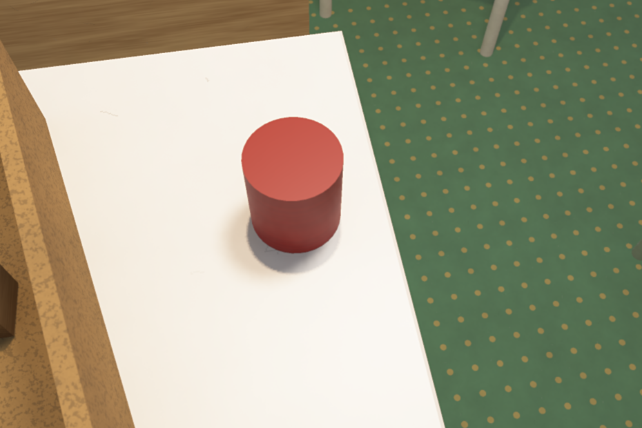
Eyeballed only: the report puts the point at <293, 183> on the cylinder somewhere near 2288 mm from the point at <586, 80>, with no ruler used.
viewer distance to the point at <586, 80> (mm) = 1429
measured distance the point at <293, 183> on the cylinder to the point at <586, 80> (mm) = 1321
